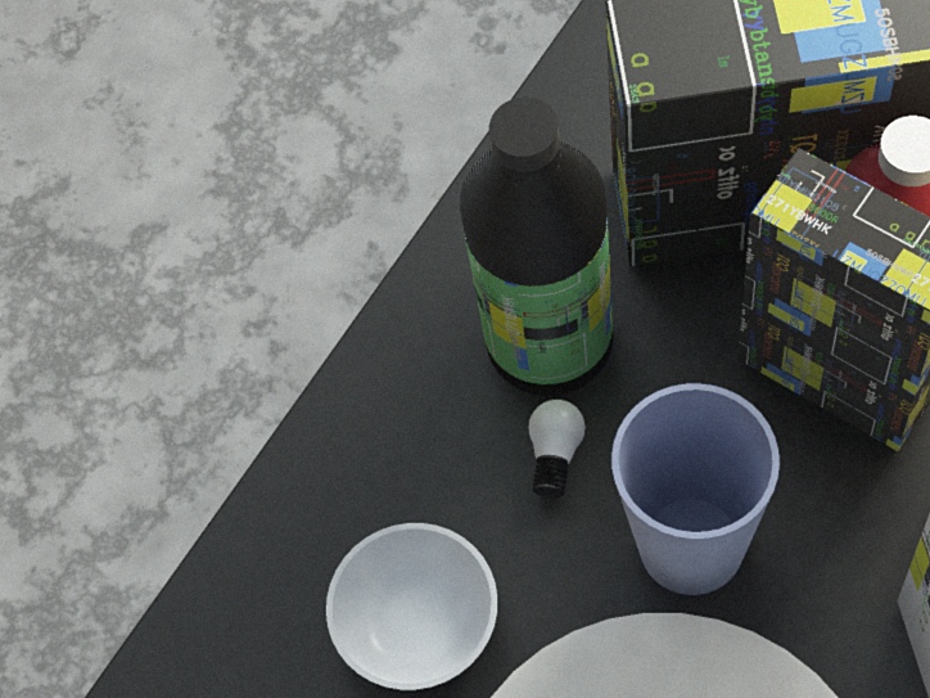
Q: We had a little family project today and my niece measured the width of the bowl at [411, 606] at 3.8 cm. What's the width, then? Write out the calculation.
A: True size ≈ 3.8 cm (from the question)
No estimate is needed, so the answer is 3.8 cm.
